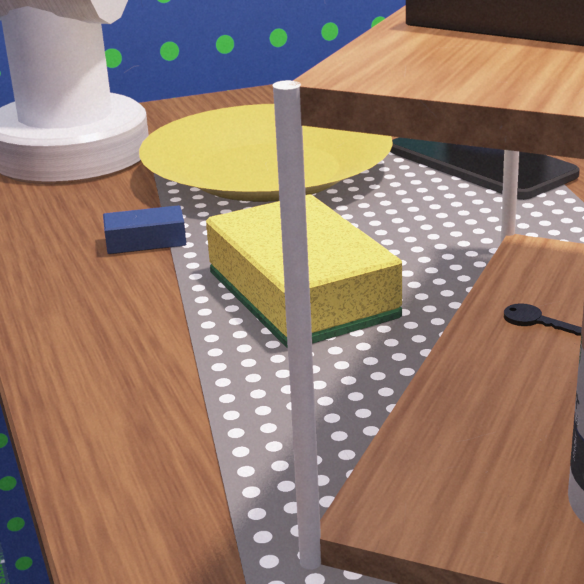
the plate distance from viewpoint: 0.846 m
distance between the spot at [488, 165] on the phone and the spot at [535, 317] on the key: 0.242 m
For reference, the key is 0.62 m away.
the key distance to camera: 0.62 m
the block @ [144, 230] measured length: 0.052 m
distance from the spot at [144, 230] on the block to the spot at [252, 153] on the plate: 0.179 m
